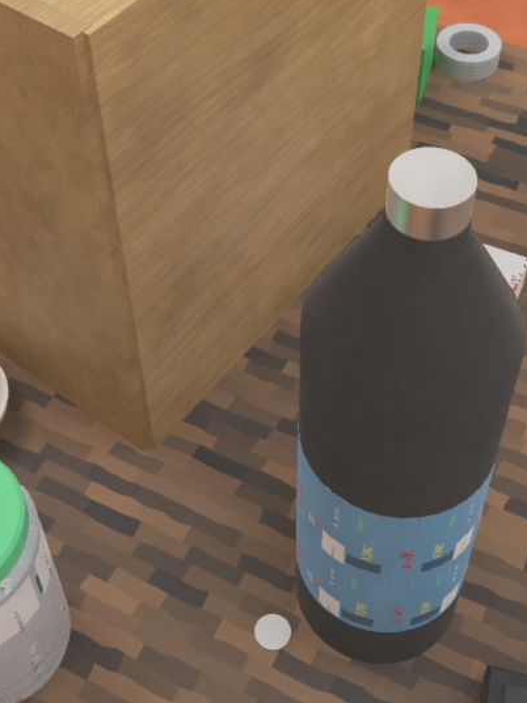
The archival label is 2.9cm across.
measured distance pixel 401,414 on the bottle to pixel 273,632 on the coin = 23.5cm
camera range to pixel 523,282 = 74.4cm
